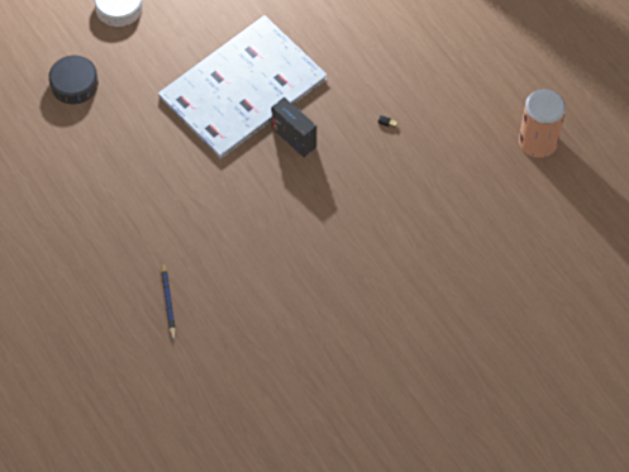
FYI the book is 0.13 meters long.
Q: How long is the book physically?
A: Using the given value, 0.13 meters.
